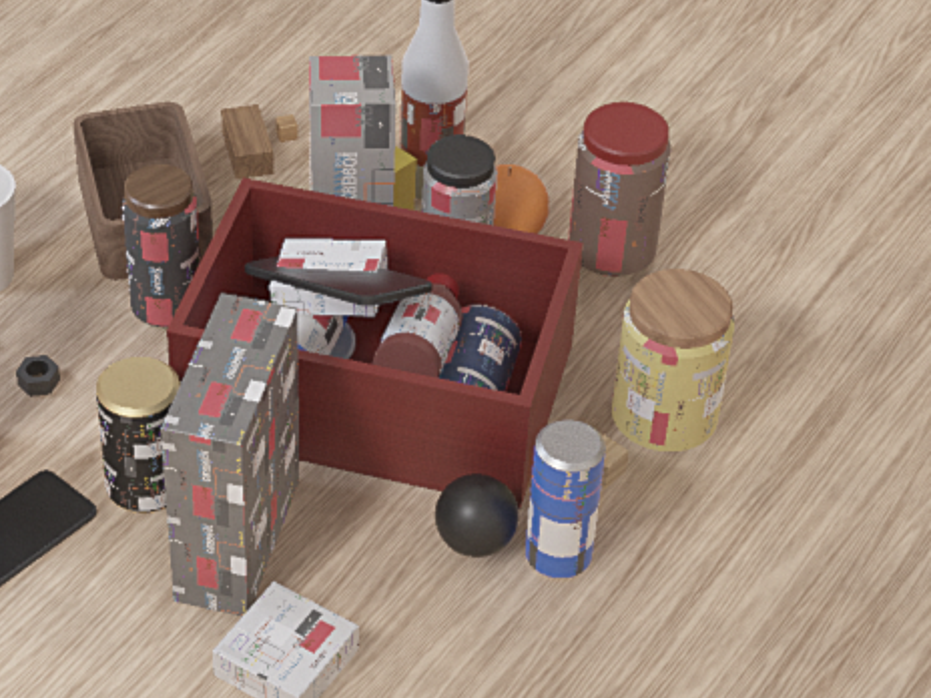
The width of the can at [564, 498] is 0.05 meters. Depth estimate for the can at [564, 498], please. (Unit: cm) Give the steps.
Real span = 5.0 cm (given)
Opposite edges: (531, 495), (597, 503)
Span in the image = sqrt((597 - 531)^2 + (503 - 495)^2) = 66 px
Focal length ≈ 2270 px
Distance = focal length * real span / span in the image = 2270 * 5.0 / 66 = 172.0 cm
